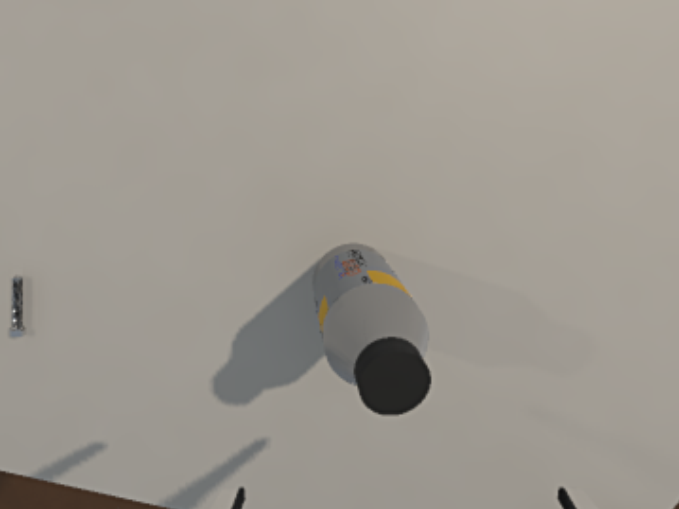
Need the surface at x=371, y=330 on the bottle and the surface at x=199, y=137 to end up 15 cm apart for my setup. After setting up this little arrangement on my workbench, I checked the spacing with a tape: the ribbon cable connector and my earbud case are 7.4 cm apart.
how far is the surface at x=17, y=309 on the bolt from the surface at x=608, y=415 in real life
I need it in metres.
0.42
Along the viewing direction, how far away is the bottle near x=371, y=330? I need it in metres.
0.2
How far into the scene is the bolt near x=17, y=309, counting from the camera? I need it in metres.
0.277
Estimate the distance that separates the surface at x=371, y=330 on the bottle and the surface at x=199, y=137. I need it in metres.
0.148
